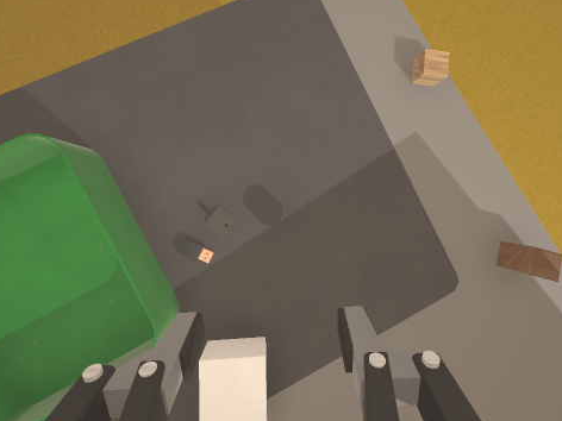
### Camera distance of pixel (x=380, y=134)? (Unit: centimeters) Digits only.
34.4

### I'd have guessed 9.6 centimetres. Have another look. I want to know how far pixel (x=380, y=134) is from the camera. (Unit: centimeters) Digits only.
34.4

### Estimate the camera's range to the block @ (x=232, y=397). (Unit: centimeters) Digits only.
30.9

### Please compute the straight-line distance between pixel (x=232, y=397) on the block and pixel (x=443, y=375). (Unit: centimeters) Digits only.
27.6

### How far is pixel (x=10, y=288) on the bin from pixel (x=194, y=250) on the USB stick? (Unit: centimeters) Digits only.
18.6

